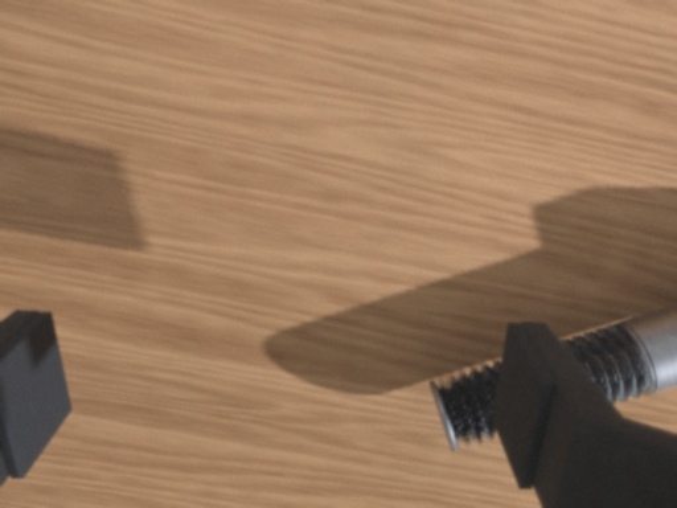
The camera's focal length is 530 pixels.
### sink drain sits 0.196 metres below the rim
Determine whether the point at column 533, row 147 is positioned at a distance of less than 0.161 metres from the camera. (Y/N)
Y.

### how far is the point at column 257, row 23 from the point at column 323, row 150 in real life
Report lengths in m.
0.034 metres.

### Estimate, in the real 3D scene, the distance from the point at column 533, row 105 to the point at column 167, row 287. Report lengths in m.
0.109 metres.

